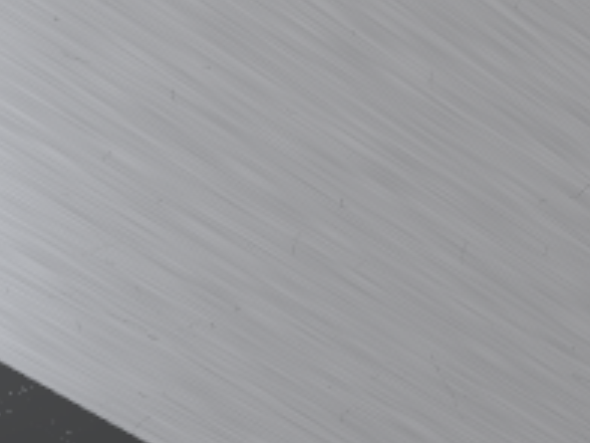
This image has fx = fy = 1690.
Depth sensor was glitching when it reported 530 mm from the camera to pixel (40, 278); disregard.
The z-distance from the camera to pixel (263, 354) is 465 mm.
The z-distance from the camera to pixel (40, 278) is 451 mm.
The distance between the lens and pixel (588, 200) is 438 mm.
